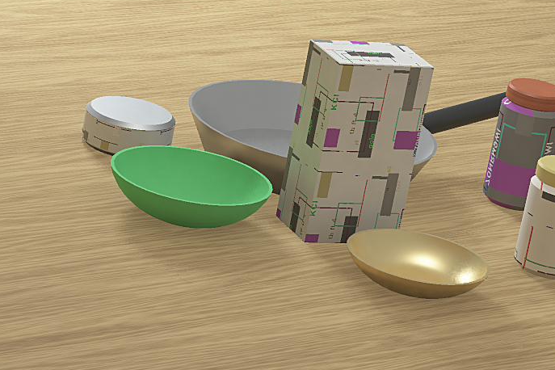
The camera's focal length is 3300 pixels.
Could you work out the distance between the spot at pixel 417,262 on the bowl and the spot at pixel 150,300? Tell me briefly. They're about 30 centimeters apart.
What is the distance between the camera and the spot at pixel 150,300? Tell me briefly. 274 centimeters, roughly.
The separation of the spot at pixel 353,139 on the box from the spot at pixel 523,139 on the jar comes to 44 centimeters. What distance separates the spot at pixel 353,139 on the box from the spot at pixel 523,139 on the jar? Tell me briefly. You said it's 44 centimeters.
